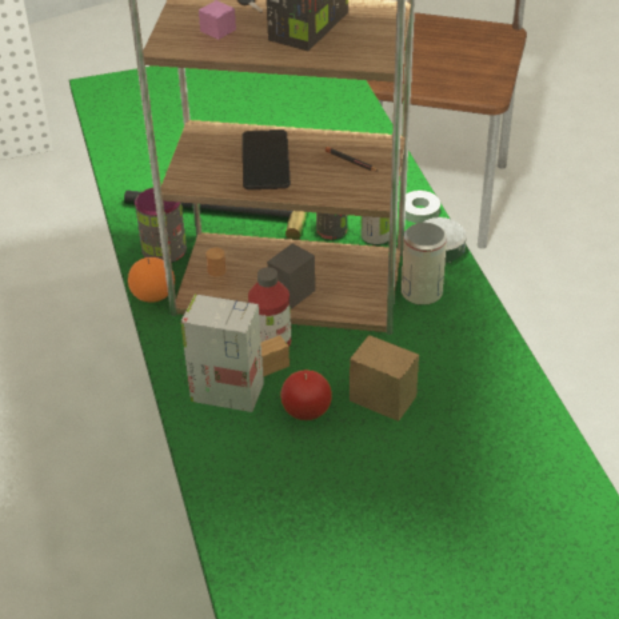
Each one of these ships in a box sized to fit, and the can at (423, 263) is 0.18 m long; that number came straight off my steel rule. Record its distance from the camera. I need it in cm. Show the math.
True span = 18.0 cm (from the question)
Opposite edges: (420, 304), (426, 223)
Span in pixels = √((426 − 420)² + (304 − 223)²) = 81 px
Focal length ≈ 1200 px
Depth = focal length × true span / span in pixels = 1200 × 18.0 / 81 = 266.7 cm
